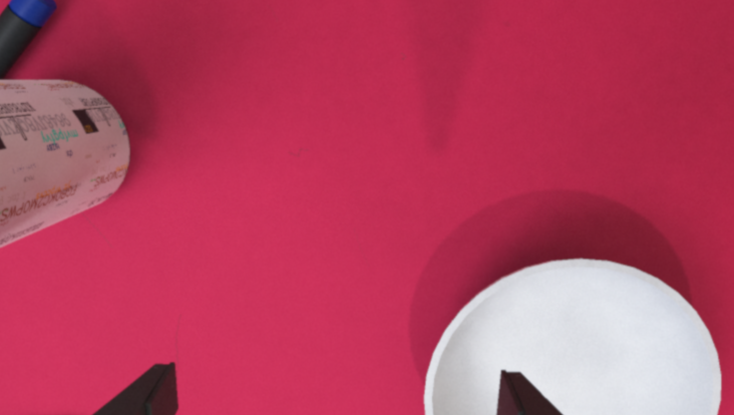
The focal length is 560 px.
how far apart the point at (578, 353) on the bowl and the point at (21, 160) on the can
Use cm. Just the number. 22.1
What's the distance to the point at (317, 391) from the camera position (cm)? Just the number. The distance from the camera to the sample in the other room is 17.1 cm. 25.4
